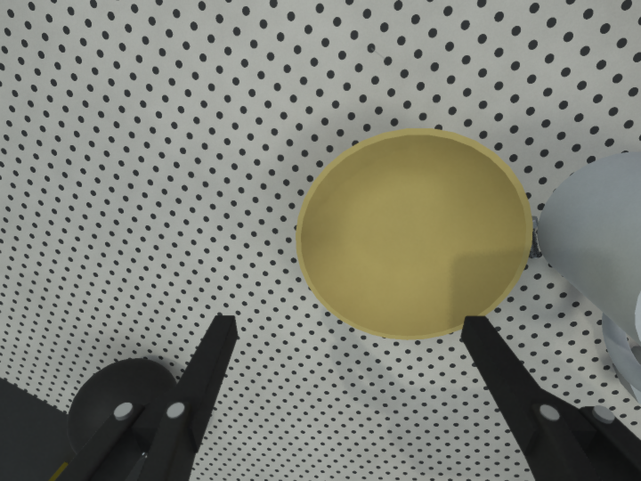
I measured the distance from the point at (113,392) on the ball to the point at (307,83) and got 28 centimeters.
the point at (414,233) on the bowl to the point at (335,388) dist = 17.2 centimeters
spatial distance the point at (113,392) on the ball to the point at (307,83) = 28 centimeters
